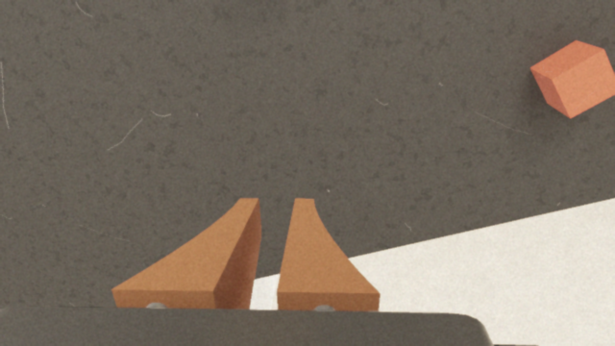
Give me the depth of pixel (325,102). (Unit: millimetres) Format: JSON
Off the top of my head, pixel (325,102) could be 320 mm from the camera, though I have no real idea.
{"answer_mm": 166}

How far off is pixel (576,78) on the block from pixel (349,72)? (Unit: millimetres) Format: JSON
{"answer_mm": 81}

